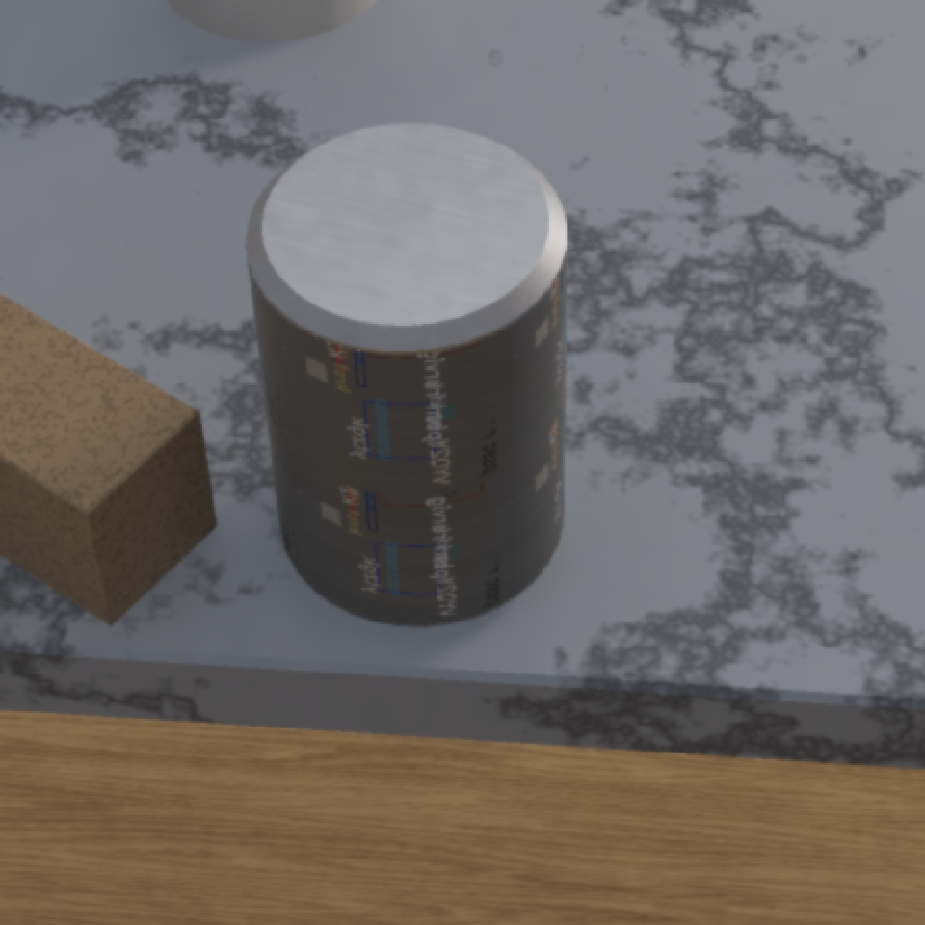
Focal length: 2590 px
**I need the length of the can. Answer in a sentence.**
It measures roughly 125 millimeters.

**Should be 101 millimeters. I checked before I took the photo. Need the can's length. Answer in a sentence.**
It's 101 millimeters long.

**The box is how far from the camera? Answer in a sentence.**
The camera is 510 millimeters from the box.

